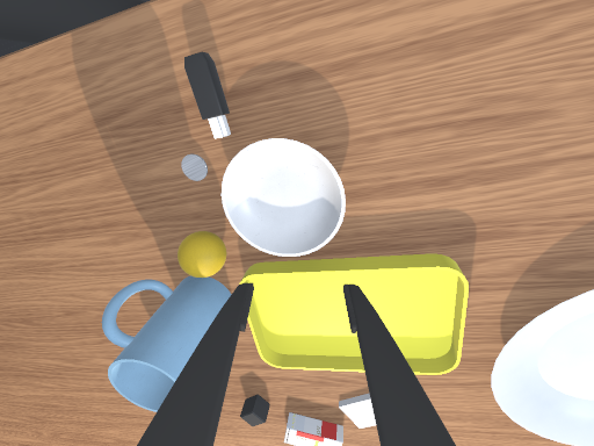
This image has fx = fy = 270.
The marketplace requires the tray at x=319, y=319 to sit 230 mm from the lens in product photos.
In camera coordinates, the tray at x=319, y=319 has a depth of 290 mm.
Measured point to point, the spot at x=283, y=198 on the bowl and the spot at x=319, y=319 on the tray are 141 mm apart.
